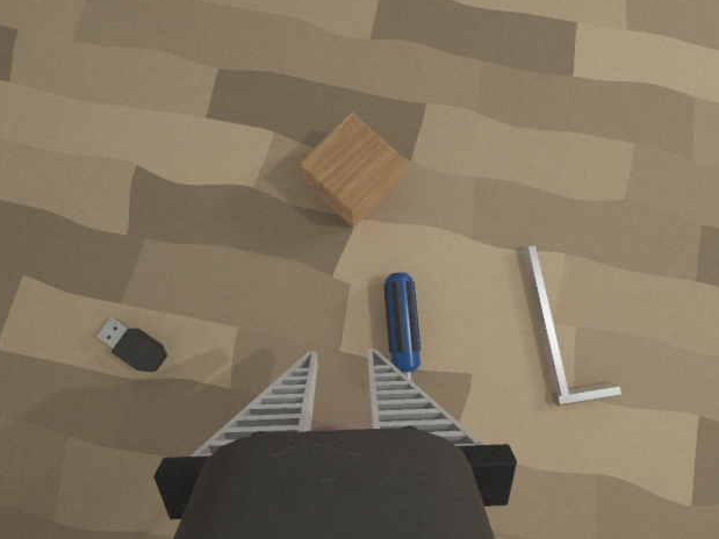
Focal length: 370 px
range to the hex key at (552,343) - 0.188 m.
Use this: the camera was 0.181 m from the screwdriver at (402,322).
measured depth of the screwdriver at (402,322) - 0.181 m.
